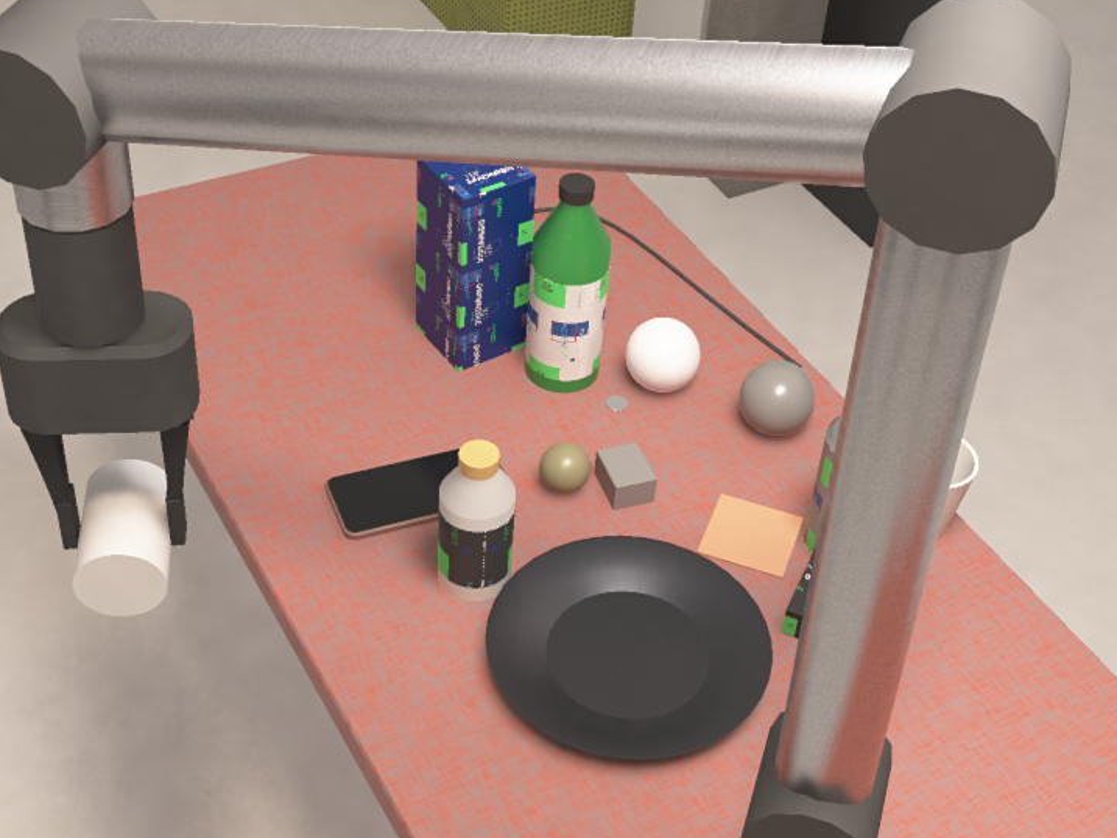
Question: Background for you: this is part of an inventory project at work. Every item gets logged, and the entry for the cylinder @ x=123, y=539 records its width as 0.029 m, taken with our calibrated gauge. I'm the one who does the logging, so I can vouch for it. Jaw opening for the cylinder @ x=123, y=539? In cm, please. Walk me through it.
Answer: True size = 2.9 cm (your figure)
There's nothing to calculate: the width is 2.9 cm.
